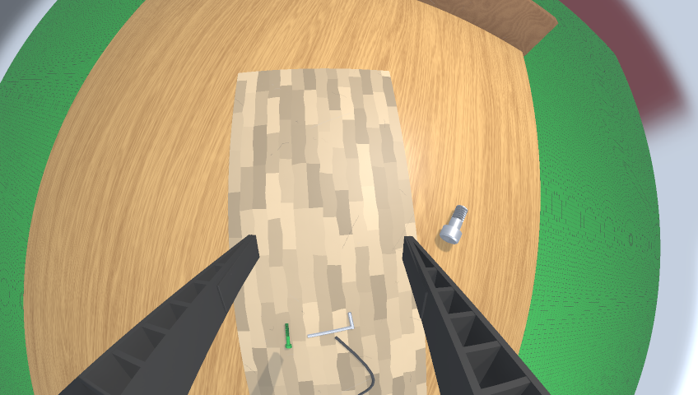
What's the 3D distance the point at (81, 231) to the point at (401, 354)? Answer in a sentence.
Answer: It's about 0.45 m.
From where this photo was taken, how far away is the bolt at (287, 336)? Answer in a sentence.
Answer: It's about 0.239 m away.
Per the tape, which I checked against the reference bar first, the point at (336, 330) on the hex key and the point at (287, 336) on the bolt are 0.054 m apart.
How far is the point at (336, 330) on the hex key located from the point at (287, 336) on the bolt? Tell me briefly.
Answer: 0.054 m, as you mentioned.
